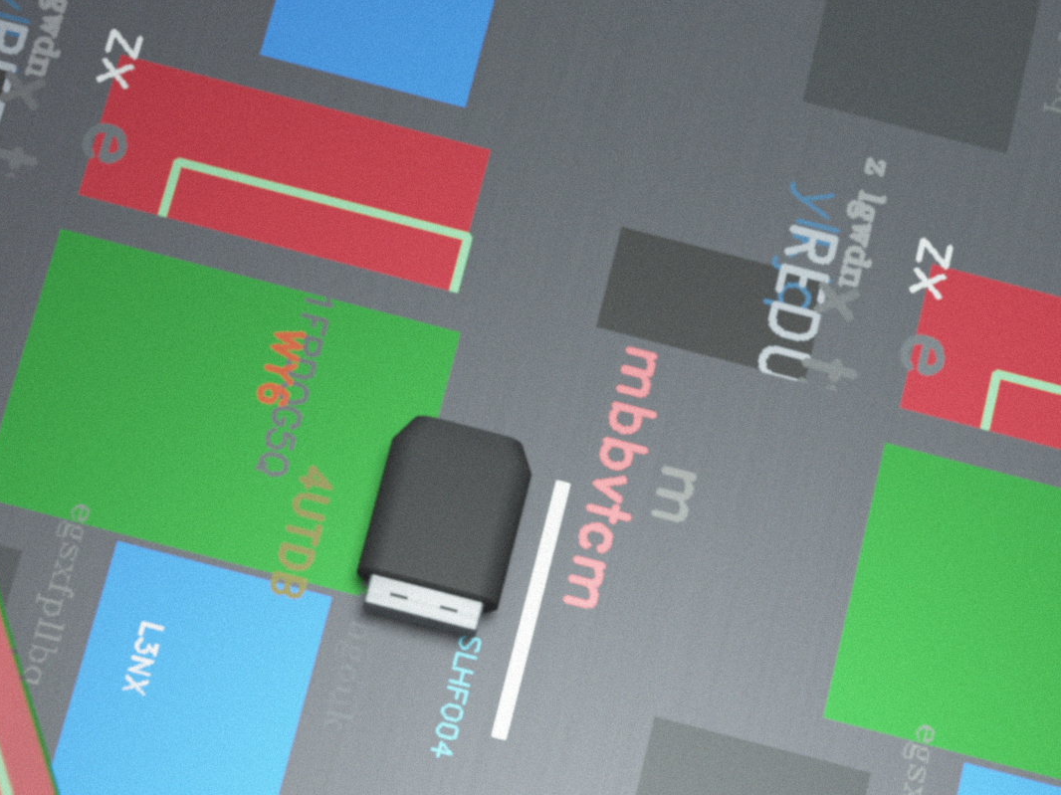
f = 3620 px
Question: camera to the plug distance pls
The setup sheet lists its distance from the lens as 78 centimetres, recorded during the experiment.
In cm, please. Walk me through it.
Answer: Depth ≈ 78.0 cm (your figure)
Answer: 78.0 cm
